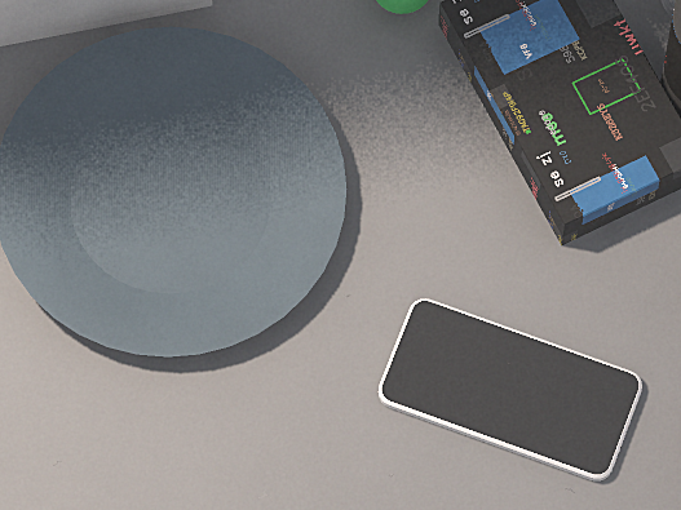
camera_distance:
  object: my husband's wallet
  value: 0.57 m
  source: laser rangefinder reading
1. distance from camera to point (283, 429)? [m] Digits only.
2.91
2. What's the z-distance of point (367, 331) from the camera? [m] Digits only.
2.93
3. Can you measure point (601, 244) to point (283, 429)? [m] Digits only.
0.23
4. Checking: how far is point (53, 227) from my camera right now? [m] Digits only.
2.94
